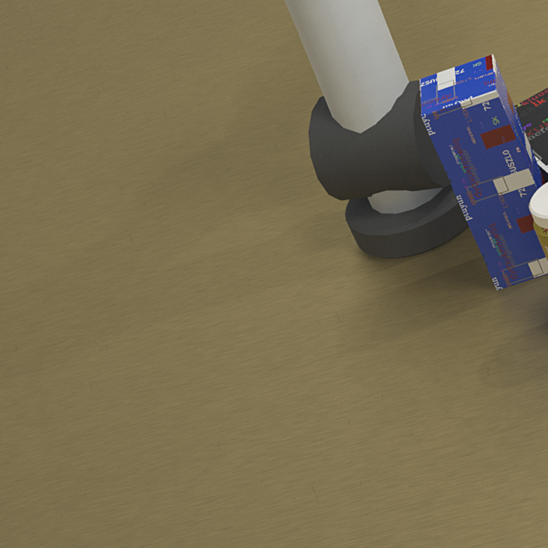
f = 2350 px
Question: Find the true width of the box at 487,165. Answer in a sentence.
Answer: I'd estimate 0.08 metres.

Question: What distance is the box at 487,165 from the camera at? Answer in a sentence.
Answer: The depth is 2.06 metres.

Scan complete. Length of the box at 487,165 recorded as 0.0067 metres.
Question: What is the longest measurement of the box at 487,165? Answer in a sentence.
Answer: About 0.21 metres, going by the photo. Is 0.0067 metres a typo?

